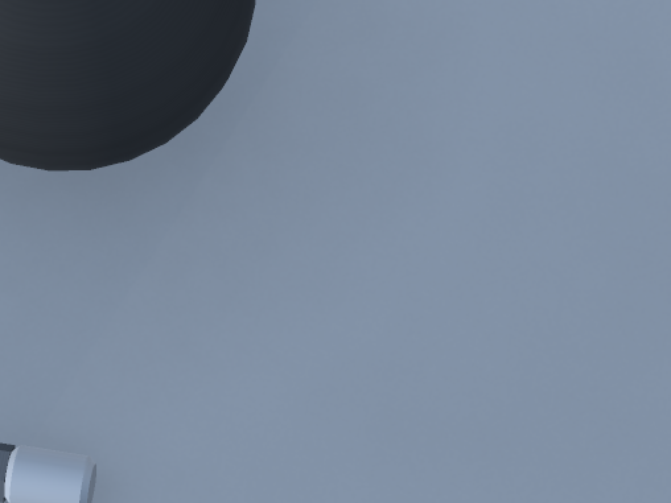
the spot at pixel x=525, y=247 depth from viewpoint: 0.78 metres
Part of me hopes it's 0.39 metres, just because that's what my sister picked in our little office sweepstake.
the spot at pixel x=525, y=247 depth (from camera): 0.78 metres
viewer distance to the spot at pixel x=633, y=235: 0.78 metres
